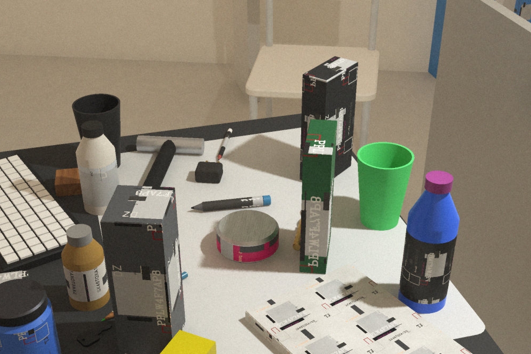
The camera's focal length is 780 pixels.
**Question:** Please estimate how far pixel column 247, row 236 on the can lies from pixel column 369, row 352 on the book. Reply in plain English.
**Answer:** Approximately 24.3 cm.

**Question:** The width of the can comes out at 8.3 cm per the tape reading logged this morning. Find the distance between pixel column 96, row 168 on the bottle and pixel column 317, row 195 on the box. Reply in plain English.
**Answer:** It comes to 33.7 cm.

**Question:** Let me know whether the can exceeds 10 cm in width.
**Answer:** No

